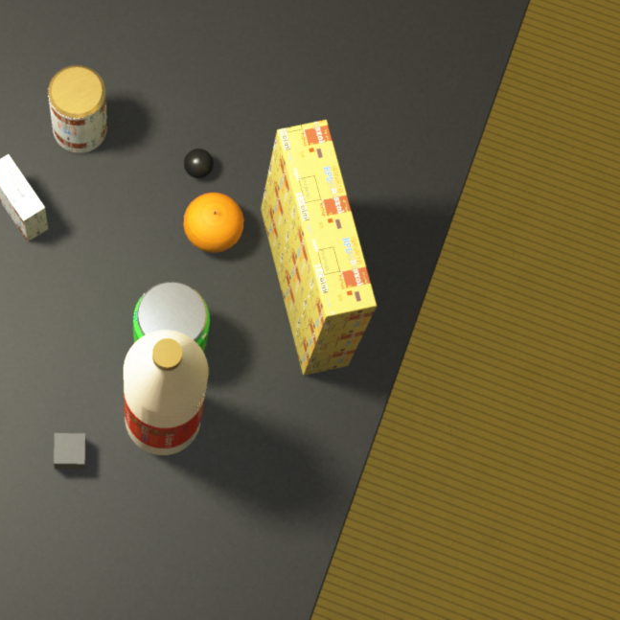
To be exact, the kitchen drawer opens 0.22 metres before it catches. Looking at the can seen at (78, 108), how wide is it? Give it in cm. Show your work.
Depth ≈ 203.7 cm
Edges: (51, 111), (106, 107)
Size in the image = √((106 - 51)² + (111 - 107)²) = 55 px
Focal length ≈ 1770 px
Real size = depth × size in the image / focal length = 203.7 × 55 / 1770 = 6.3 cm
